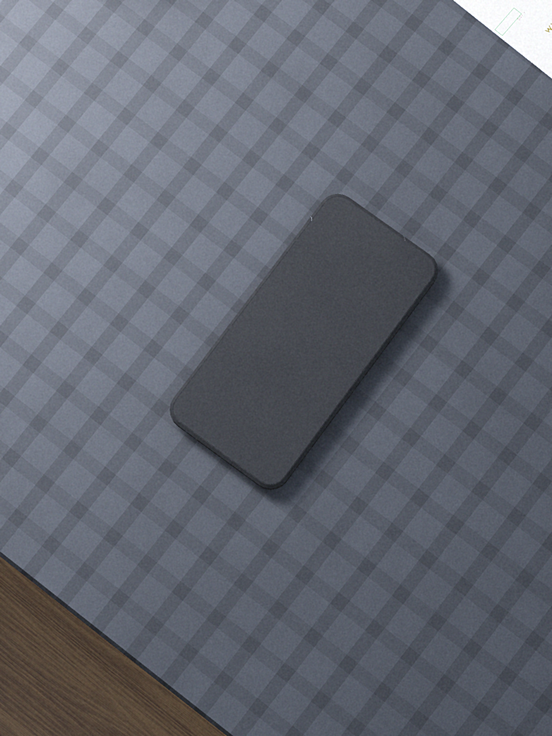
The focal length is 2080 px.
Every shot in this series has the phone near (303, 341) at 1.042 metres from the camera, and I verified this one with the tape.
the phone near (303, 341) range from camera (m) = 1.042
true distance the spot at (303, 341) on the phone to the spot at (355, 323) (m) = 0.028
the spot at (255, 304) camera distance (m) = 1.046
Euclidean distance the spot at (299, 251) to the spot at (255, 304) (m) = 0.035
